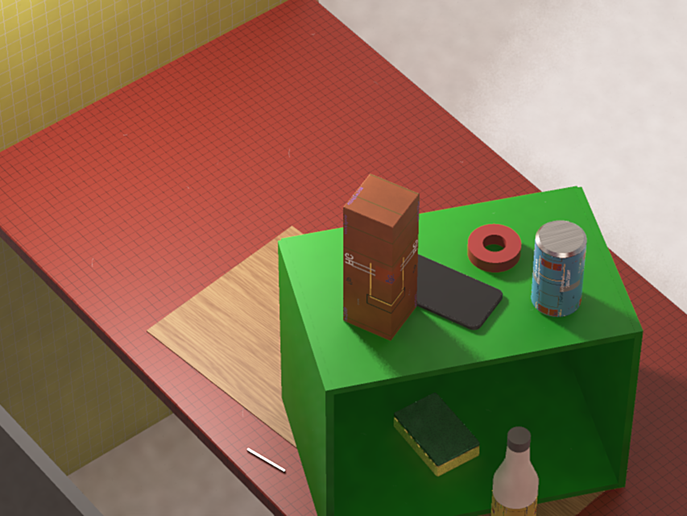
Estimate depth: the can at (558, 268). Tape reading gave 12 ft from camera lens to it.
12 ft

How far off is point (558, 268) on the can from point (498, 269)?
0.5 ft

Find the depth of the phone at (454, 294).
12.3 ft

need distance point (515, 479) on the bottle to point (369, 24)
7.4 ft

